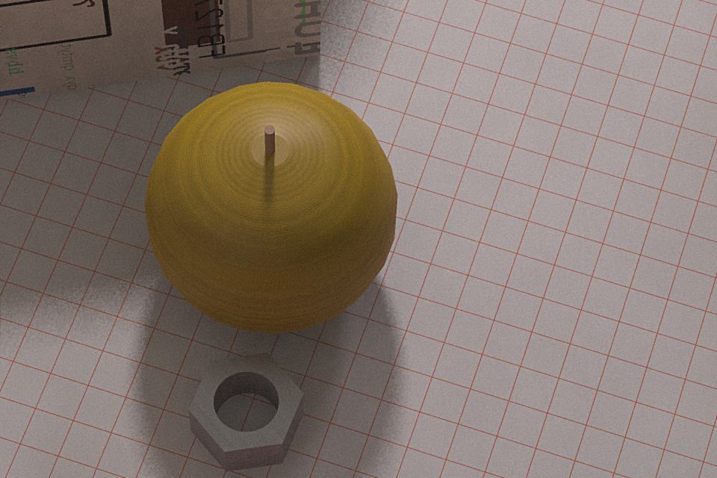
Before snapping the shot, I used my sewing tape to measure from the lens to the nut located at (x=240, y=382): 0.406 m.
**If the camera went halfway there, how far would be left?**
0.203 m

